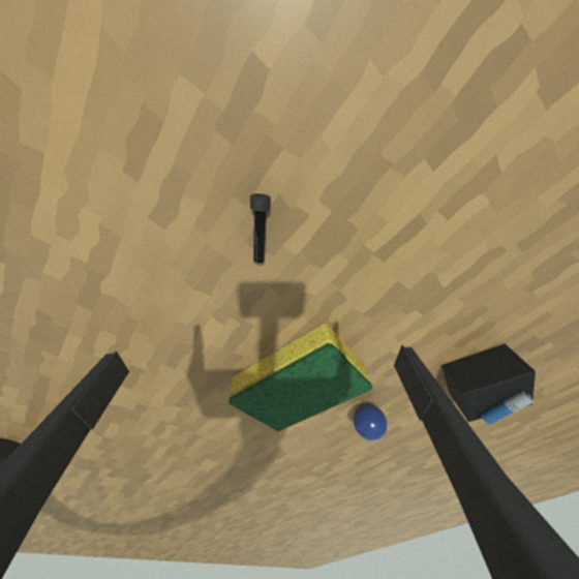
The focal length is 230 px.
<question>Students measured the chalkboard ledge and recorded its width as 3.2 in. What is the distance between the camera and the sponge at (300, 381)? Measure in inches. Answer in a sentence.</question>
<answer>The distance from the camera to the sponge at (300, 381) is 7.8 in.</answer>
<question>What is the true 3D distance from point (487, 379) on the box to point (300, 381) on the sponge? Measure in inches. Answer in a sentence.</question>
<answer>A straight line from point (487, 379) on the box to point (300, 381) on the sponge would be 6.8 in long.</answer>
